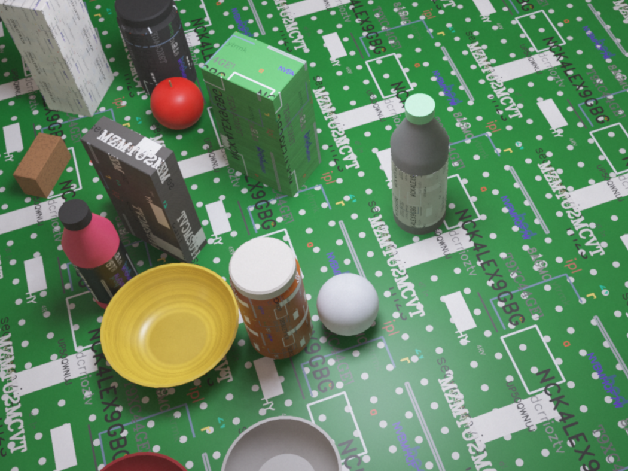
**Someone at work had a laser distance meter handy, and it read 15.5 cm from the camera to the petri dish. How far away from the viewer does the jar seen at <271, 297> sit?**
82.3 cm

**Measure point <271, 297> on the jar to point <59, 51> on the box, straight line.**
44.7 cm

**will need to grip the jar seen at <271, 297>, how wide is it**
6.6 cm

